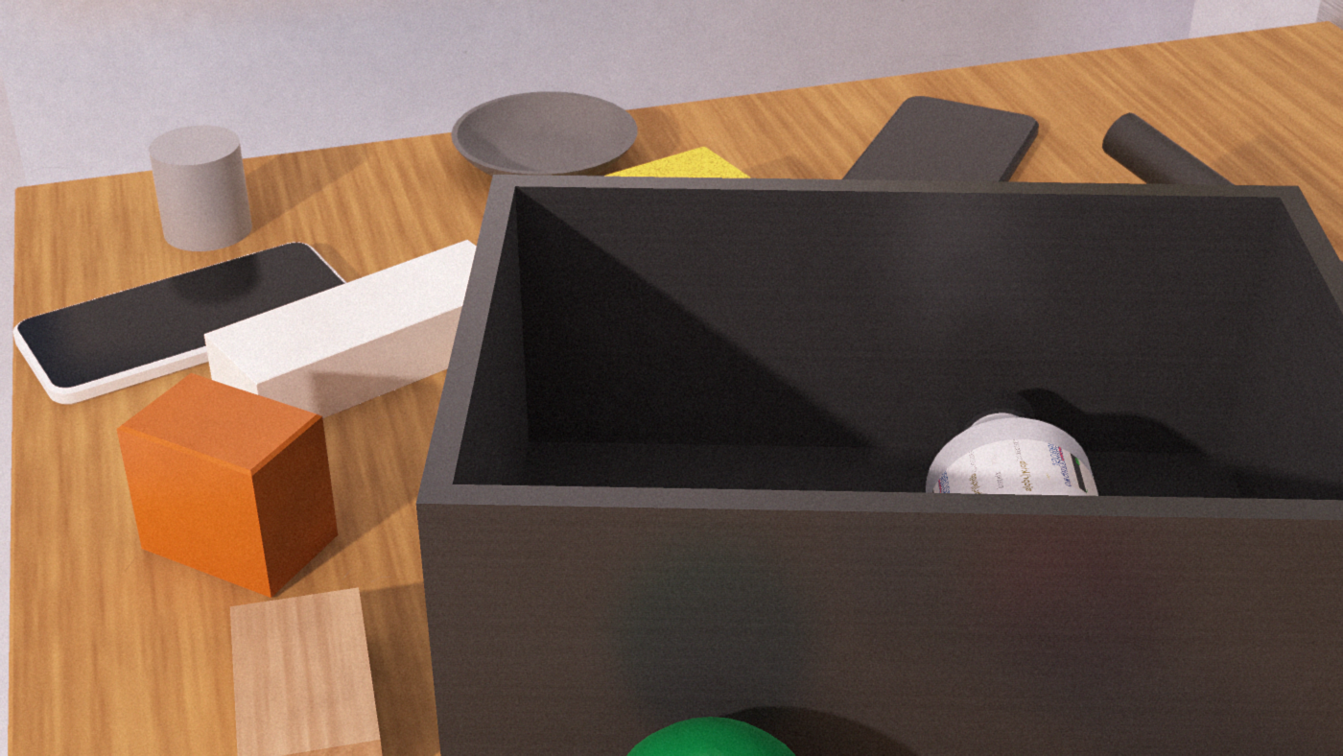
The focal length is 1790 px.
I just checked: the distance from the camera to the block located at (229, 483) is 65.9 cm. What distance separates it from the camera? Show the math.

Distance from the camera ≈ 65.9 cm (from the question)
So the depth is 65.9 cm.
